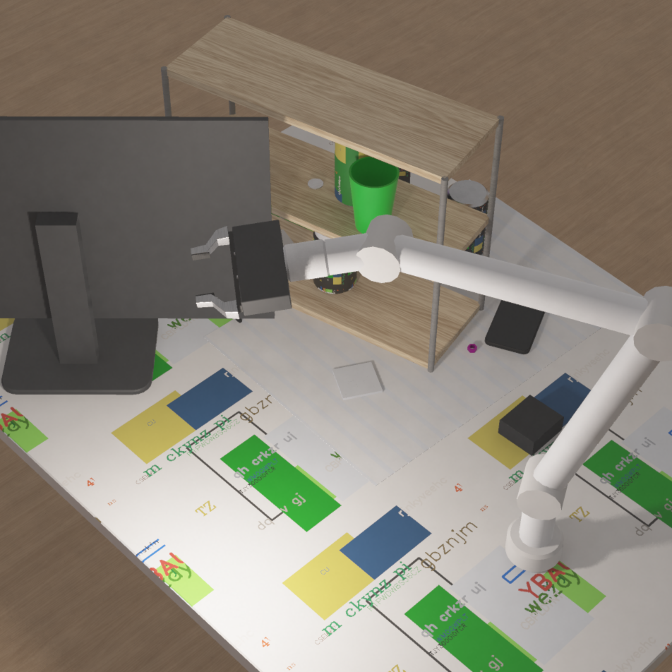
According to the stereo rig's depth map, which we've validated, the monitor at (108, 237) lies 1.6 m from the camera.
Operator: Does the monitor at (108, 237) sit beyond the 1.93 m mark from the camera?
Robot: no
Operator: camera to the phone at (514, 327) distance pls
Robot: 1.76 m
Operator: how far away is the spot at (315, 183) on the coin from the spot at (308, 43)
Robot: 1.41 m
